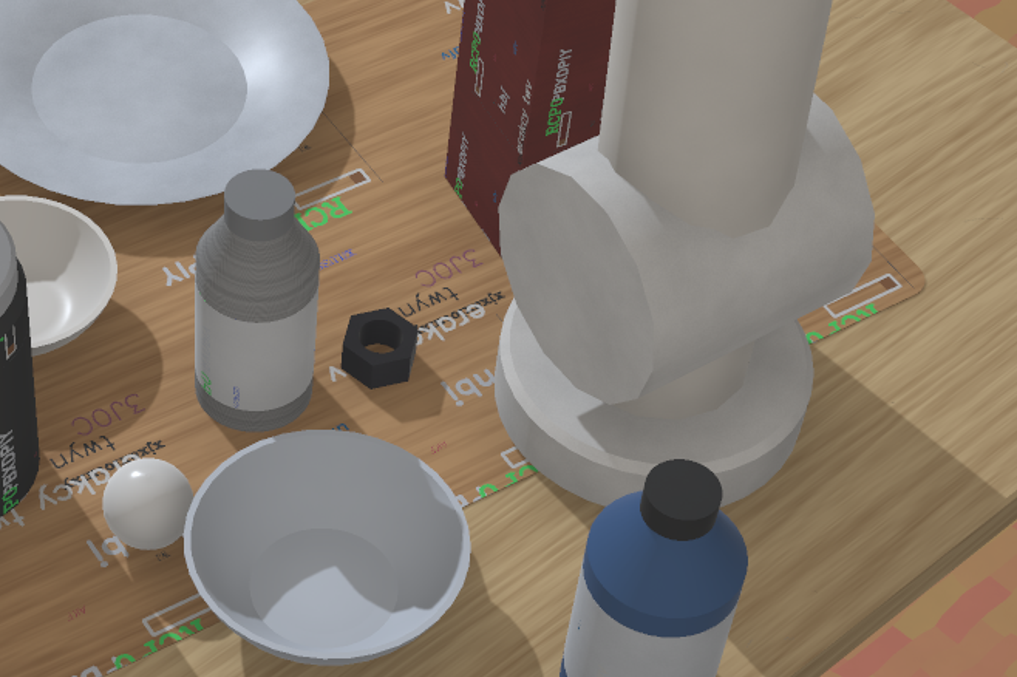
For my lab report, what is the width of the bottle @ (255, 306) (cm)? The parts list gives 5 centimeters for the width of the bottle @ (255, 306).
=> It's 5 cm.
